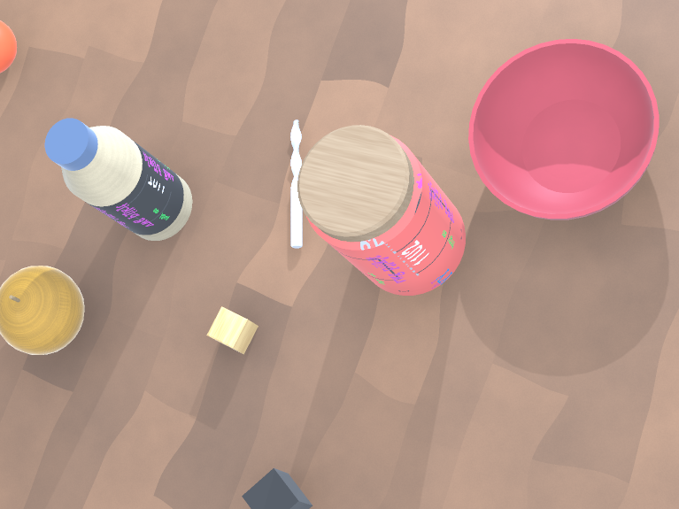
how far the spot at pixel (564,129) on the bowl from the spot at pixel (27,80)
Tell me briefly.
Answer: approx 407 millimeters
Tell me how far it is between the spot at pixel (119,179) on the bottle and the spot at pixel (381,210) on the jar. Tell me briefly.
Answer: Around 193 millimeters.
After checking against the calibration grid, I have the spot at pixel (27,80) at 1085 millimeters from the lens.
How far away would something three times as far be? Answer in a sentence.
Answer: That comes to 3255 millimeters.
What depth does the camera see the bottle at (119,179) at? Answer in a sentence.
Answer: That's 922 millimeters.
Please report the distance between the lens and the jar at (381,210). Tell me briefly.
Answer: 820 millimeters.
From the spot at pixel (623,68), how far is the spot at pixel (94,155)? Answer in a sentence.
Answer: It comes to 333 millimeters.
